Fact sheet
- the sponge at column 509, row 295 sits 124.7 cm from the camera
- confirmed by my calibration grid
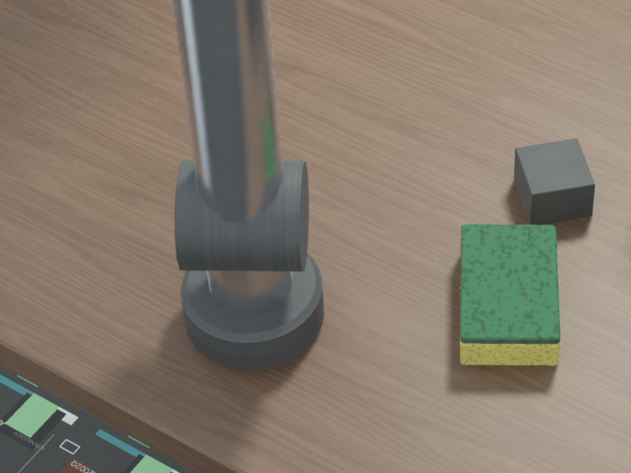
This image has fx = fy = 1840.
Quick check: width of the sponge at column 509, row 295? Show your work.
Distance from the camera ≈ 124.7 cm (your figure)
Edge pixels: (461, 294), (558, 294)
Span in pixels = 558 − 461 = 97 px
True span = distance from the camera × span in pixels ÷ focal length = 124.7 × 97 ÷ 1840 = 6.6 cm
